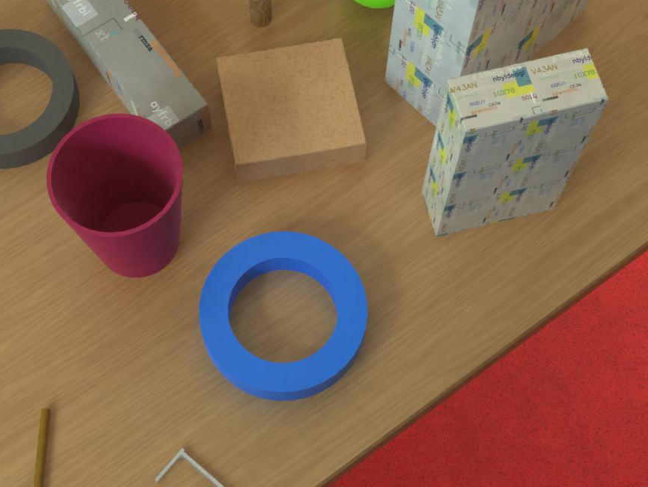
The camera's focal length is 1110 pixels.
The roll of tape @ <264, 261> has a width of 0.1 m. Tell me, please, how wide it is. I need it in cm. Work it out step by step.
True span = 10.0 cm (your figure)
So the width is 10.0 cm.
